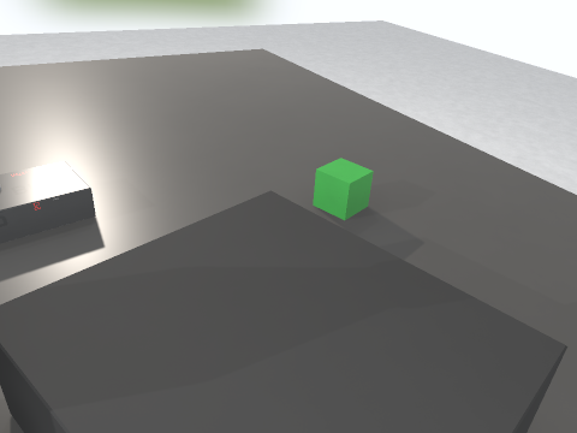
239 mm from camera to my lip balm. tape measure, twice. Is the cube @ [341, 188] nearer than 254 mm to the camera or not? No
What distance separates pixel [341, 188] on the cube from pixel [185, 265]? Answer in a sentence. The segment joining pixel [341, 188] on the cube and pixel [185, 265] has a length of 189 mm.
